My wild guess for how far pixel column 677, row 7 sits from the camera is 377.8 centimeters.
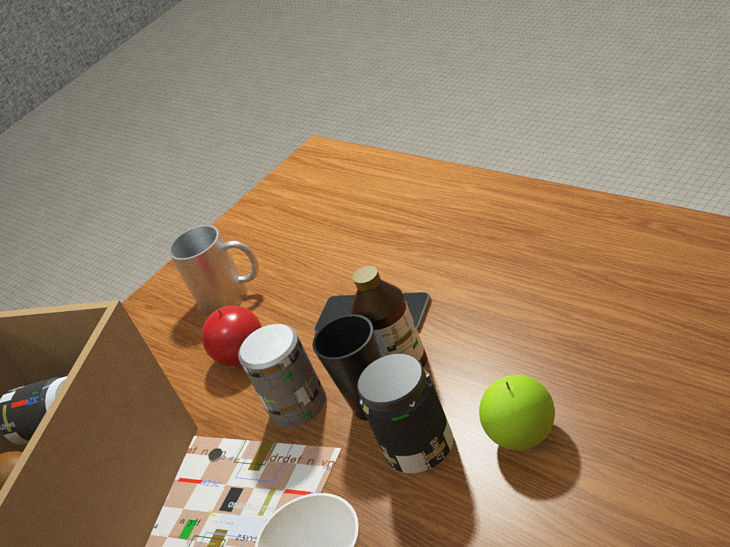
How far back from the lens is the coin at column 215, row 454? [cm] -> 127.8
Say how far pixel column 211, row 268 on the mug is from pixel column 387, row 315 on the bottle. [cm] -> 34
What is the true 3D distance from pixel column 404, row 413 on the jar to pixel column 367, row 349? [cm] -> 10.7
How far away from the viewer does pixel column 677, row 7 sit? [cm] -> 338.9
